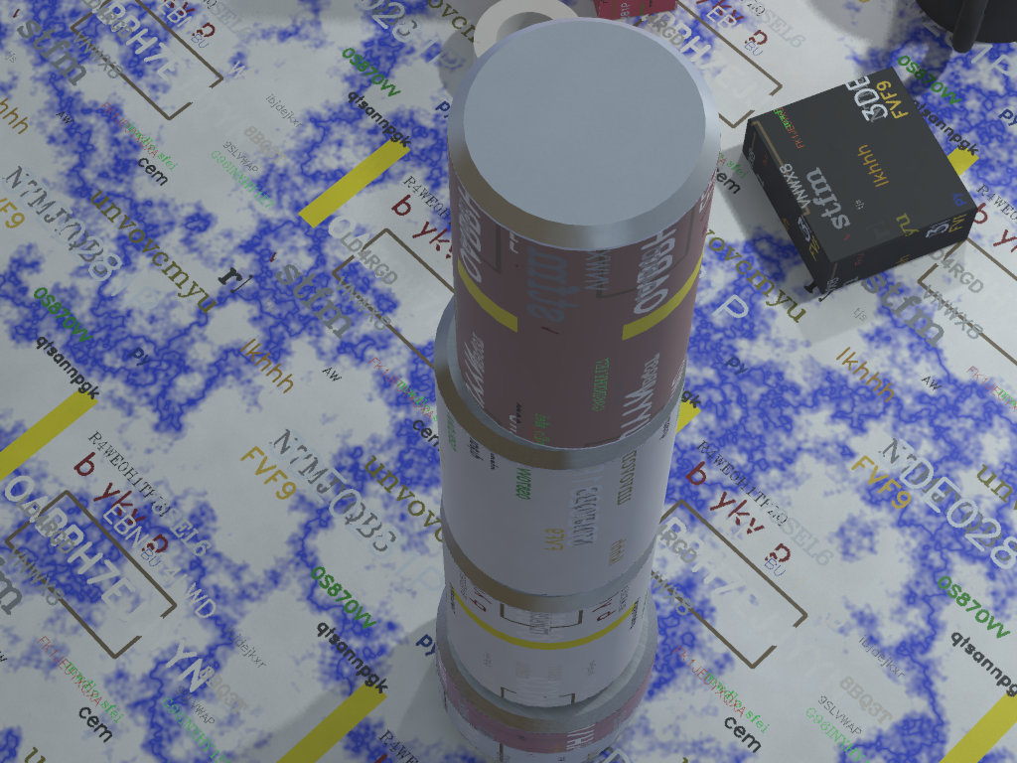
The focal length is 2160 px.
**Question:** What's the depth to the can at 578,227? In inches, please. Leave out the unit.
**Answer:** 19.8

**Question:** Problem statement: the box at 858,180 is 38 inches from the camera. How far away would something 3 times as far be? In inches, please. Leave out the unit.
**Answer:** 114

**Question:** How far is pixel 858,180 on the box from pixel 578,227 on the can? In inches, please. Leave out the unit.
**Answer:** 19

